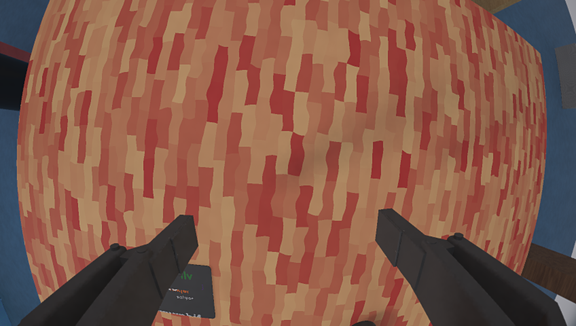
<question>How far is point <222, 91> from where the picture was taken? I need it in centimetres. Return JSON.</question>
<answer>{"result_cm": 16.1}</answer>
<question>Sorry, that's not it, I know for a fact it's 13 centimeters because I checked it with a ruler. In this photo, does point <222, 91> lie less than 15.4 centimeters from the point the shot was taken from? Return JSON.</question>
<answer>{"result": true}</answer>
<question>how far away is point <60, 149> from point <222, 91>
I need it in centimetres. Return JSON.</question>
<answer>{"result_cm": 12.9}</answer>
